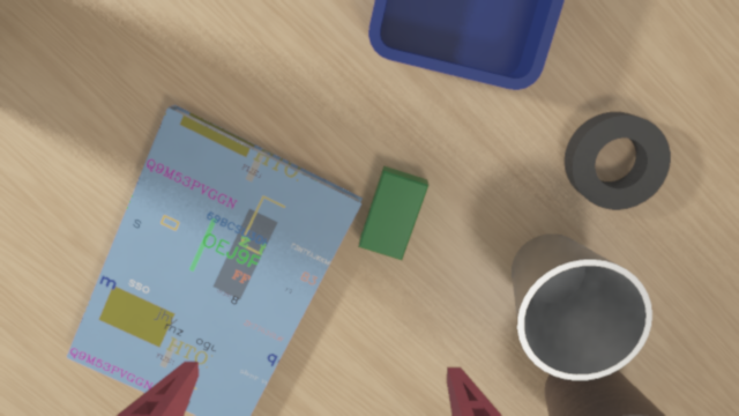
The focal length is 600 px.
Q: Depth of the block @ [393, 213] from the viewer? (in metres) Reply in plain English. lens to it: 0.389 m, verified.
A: Depth: 0.389 m.
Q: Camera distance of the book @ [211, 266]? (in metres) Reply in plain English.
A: Depth: 0.407 m.
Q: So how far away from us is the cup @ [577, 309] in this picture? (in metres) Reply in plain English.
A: It's 0.401 m away.
